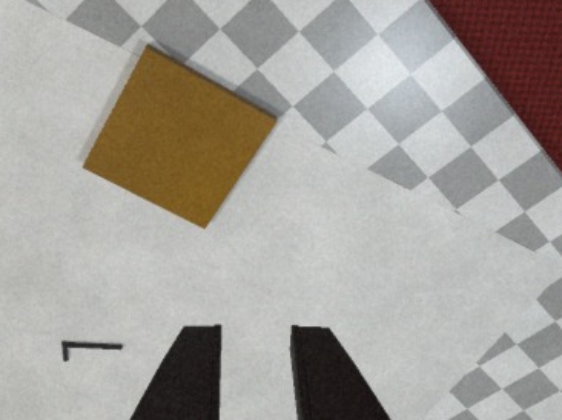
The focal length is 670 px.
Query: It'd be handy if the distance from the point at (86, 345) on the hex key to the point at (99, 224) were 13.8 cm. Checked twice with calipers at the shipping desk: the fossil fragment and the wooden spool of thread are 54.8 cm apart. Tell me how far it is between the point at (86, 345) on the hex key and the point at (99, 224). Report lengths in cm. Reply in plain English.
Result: They're about 10.3 cm apart.
